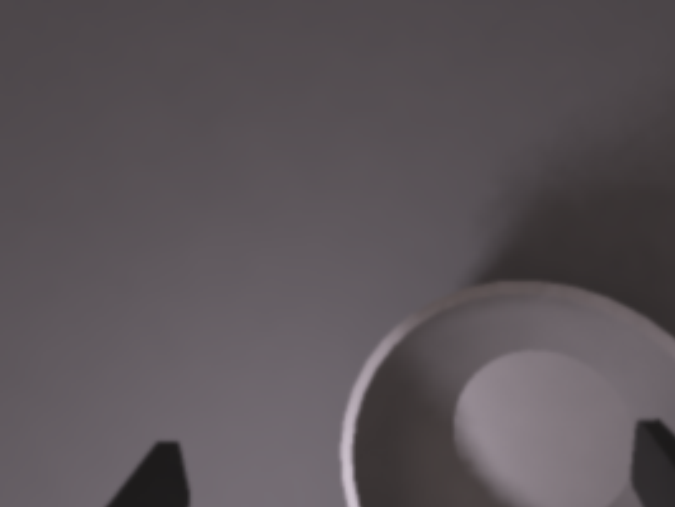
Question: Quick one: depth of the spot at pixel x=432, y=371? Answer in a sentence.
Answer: The spot at pixel x=432, y=371 is at a depth of 175 mm.

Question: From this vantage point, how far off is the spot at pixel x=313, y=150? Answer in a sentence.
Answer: The spot at pixel x=313, y=150 sits 204 mm from the camera.

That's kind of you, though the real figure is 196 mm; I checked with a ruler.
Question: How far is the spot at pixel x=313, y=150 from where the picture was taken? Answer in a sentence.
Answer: The spot at pixel x=313, y=150 sits 196 mm from the camera.

